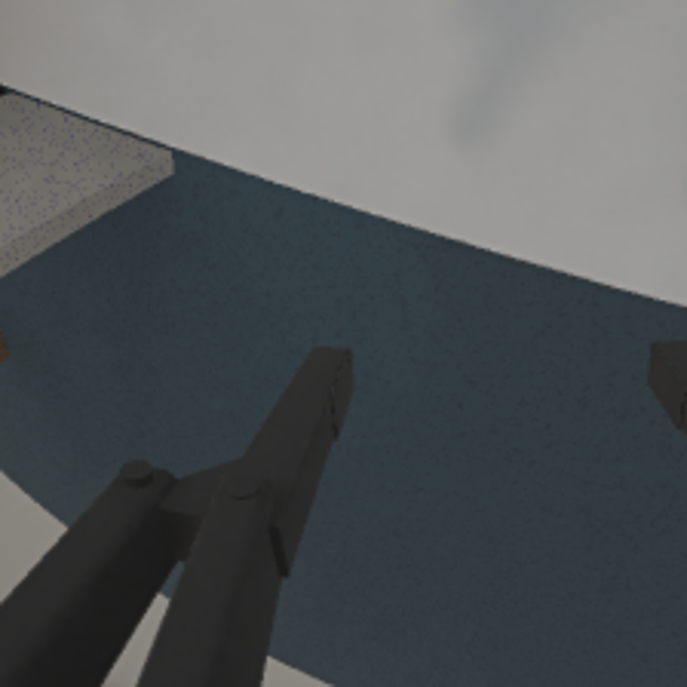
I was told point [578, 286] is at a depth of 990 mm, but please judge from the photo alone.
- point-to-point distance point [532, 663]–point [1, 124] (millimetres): 2801
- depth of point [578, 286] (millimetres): 1129
